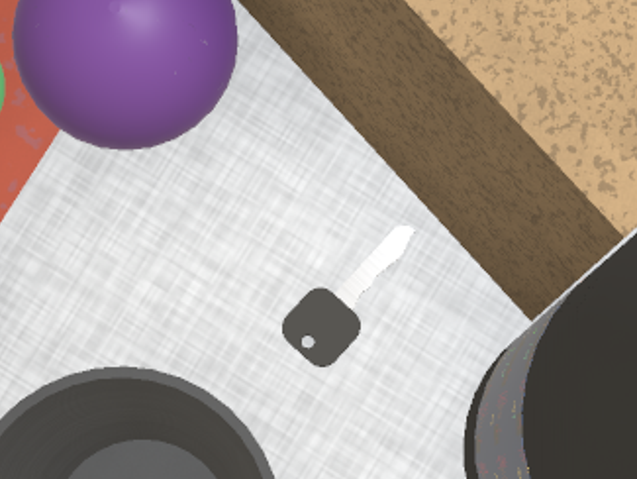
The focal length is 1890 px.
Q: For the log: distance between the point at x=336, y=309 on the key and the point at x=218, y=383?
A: 43 millimeters
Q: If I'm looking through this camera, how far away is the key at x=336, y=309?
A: 580 millimeters
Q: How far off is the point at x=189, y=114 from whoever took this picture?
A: 548 millimeters
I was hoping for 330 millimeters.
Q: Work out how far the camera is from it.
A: 548 millimeters
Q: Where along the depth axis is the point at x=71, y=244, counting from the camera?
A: 585 millimeters
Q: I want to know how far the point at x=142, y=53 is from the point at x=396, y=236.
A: 105 millimeters
